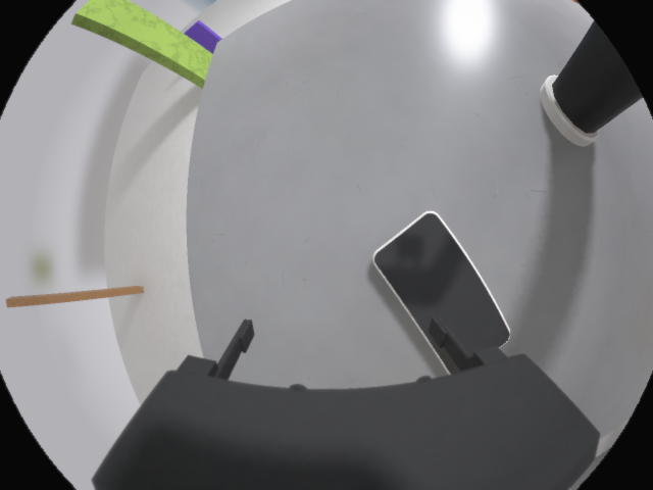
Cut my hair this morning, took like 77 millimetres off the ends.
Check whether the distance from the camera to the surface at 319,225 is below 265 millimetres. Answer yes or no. yes
